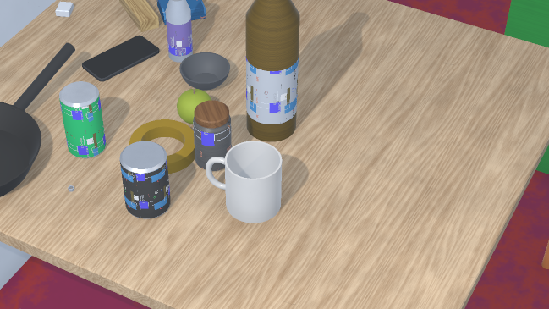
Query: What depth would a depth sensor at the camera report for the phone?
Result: 196cm
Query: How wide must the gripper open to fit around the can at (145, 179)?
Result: 7cm
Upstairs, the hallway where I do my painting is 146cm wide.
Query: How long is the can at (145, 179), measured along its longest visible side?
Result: 12cm
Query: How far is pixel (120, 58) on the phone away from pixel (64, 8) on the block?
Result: 20cm
